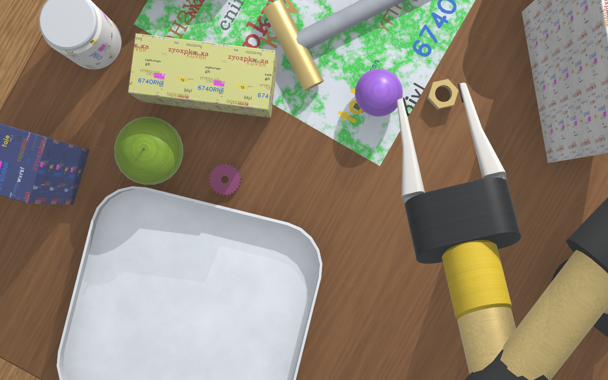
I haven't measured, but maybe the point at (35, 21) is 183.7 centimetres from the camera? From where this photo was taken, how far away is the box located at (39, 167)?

~102.7 centimetres

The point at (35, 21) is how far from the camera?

~216.1 centimetres

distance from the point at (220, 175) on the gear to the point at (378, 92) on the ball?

~21.6 centimetres

